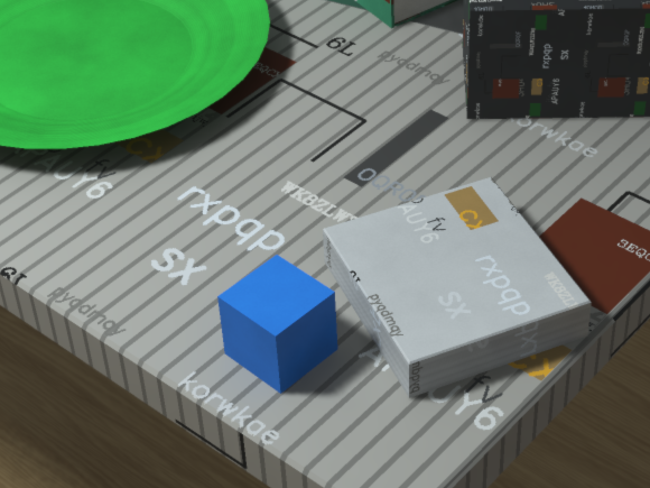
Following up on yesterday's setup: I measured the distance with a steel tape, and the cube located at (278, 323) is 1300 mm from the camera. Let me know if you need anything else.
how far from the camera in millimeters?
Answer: 1300 mm
